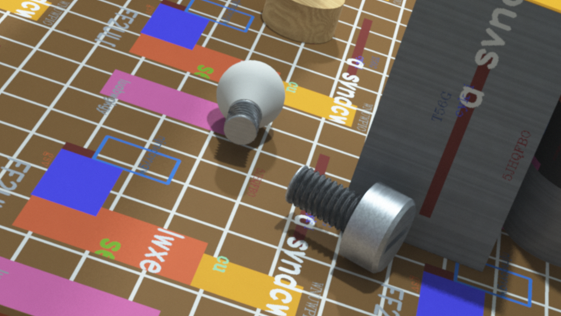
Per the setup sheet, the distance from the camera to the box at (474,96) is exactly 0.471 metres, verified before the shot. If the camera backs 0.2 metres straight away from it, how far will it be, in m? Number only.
0.671

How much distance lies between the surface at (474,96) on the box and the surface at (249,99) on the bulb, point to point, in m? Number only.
0.096

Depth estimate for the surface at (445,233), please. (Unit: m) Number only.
0.499

